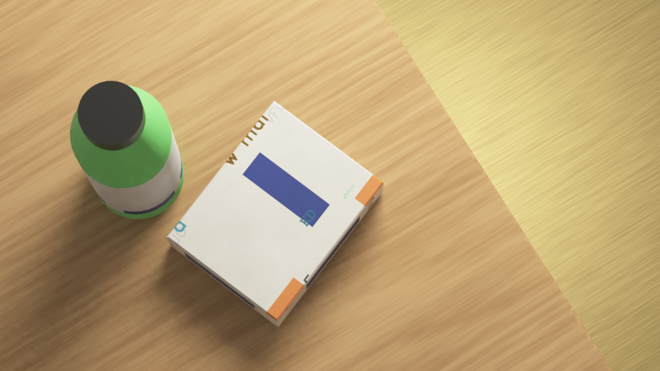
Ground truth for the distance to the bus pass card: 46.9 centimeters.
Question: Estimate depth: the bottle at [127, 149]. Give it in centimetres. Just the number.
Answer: 95.6

